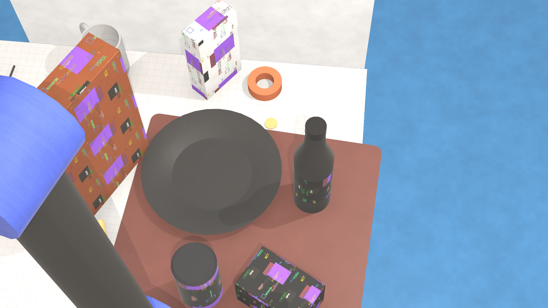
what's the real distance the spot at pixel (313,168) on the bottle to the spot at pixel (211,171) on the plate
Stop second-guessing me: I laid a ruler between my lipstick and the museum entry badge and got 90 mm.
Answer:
Close to 230 mm.
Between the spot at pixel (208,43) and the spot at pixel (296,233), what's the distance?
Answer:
333 mm
